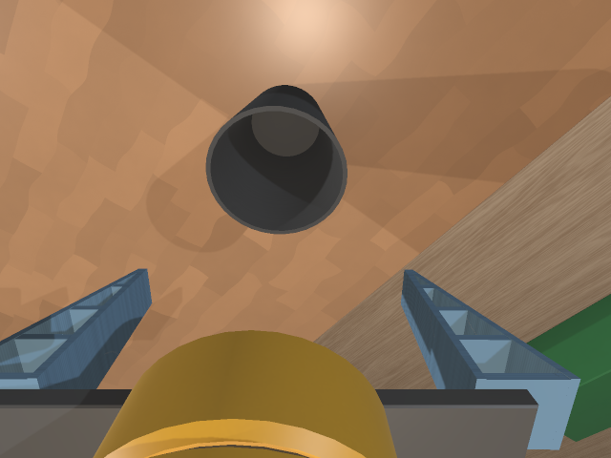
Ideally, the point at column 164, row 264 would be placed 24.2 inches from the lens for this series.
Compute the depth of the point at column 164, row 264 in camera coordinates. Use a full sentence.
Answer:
The depth at the point at column 164, row 264 is 16.7 inches.
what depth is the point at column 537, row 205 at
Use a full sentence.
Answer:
In camera coordinates, the point at column 537, row 205 has a depth of 44.8 inches.
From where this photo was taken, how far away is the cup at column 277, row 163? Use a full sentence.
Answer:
In camera coordinates, the cup at column 277, row 163 has a depth of 13.2 inches.
